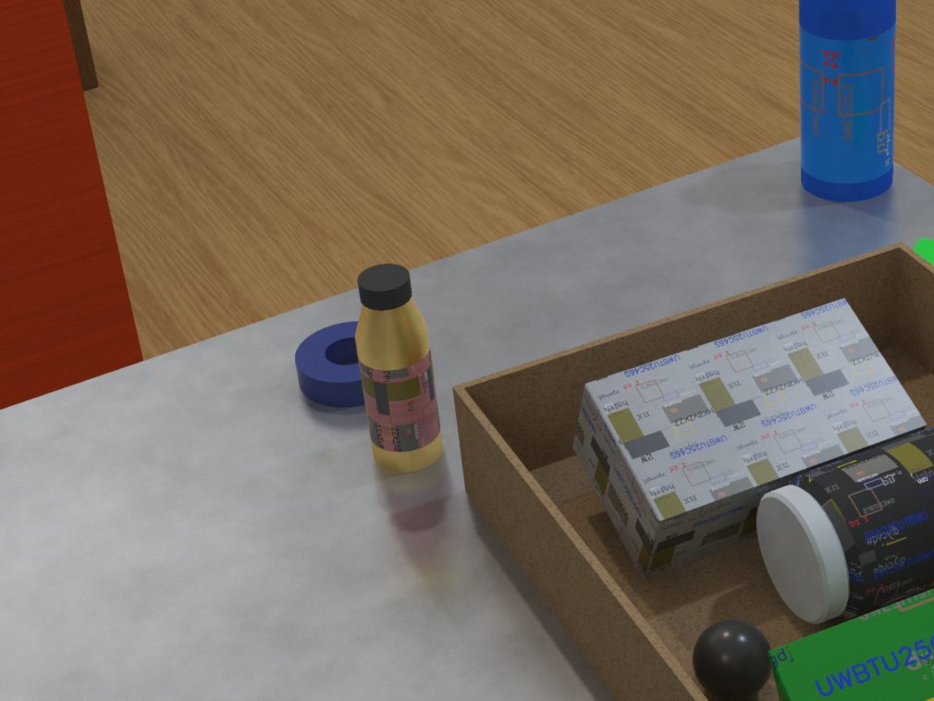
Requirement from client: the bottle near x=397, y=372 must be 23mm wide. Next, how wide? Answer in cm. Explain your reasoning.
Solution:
Distance from the camera ≈ 113.2 cm
Endpoints: (361, 372), (431, 362)
Span in the image = √((431 - 361)² + (372 - 362)²) = 71 px
Focal length ≈ 1950 px
True span = distance from the camera · span in the image / focal length = 113.2 · 71 / 1950 = 4.1 cm
